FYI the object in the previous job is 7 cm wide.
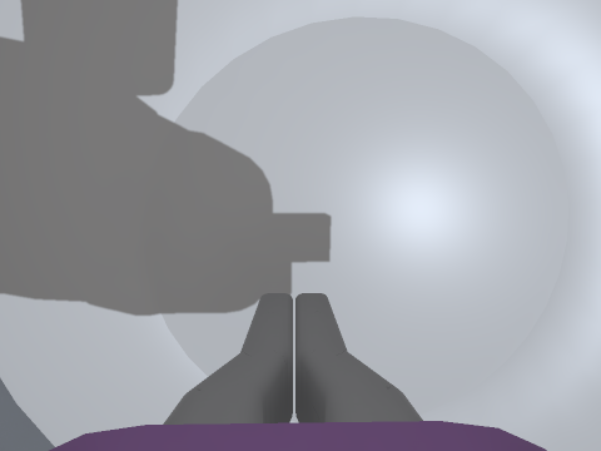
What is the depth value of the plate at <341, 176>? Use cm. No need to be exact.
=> About 12 cm
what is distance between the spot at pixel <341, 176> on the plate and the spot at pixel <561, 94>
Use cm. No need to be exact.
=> About 7 cm
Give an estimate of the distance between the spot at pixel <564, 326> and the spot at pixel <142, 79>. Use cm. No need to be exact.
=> About 16 cm
